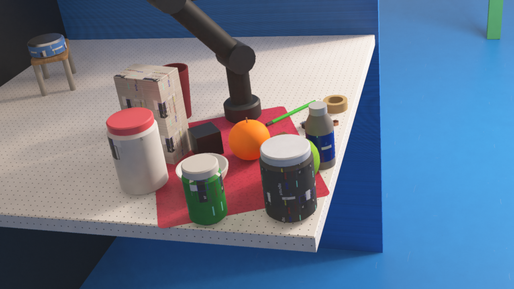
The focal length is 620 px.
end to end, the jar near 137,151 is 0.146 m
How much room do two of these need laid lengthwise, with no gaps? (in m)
0.292 m

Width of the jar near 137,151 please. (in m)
0.082 m

